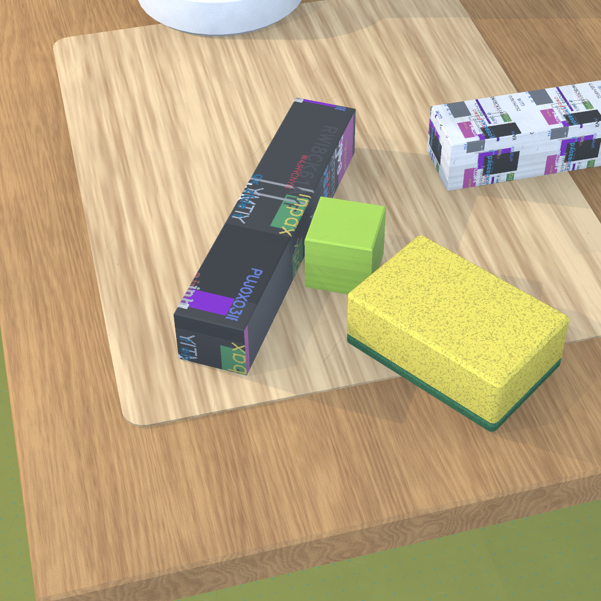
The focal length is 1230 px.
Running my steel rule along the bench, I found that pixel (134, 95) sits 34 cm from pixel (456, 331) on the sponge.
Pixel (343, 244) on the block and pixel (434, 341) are 8.9 cm apart.
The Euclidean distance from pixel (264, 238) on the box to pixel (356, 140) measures 15.6 cm.
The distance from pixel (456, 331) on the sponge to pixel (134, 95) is 34 cm.
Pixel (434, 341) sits 65.1 cm from the camera.
